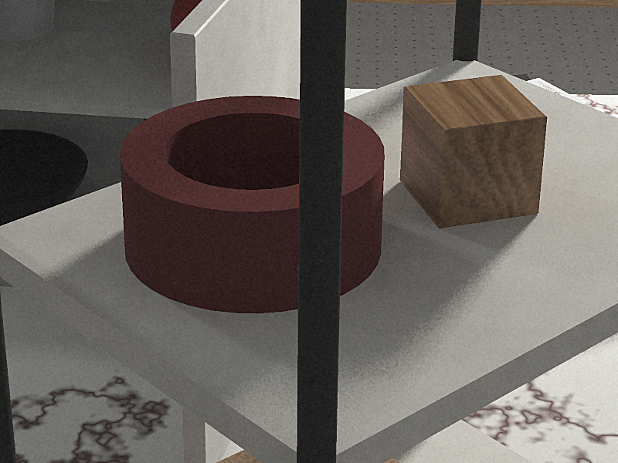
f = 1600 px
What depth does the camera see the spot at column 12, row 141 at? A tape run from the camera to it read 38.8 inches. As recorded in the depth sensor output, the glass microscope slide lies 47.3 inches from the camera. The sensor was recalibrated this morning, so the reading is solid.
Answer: 38.8 inches
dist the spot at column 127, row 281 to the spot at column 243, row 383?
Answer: about 2.7 inches
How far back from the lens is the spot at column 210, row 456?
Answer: about 28.5 inches
